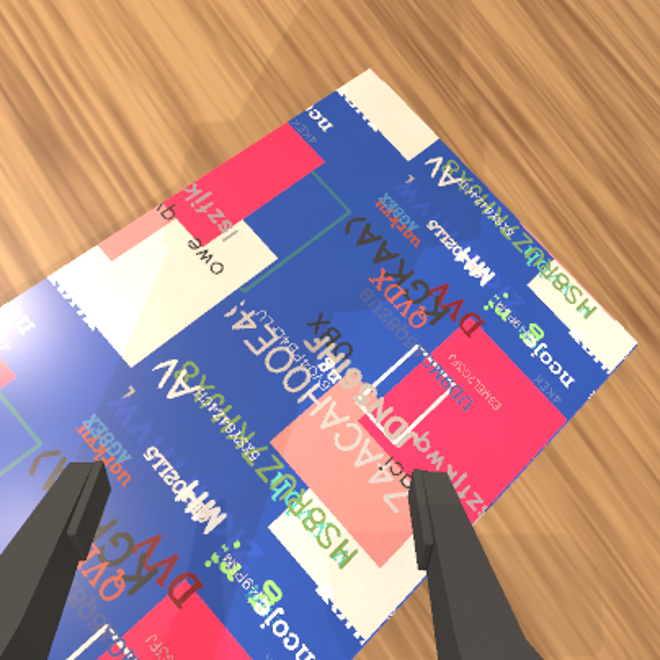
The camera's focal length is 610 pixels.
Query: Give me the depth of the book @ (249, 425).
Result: The book @ (249, 425) sits about 8.3 inches away.
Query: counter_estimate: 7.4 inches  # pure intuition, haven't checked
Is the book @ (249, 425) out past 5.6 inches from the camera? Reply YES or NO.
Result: YES
